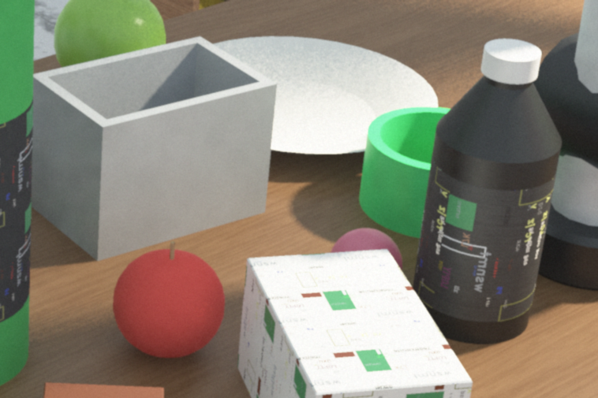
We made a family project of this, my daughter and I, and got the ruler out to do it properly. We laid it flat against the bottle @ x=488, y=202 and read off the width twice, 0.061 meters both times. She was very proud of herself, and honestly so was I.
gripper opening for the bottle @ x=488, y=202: 0.061 meters
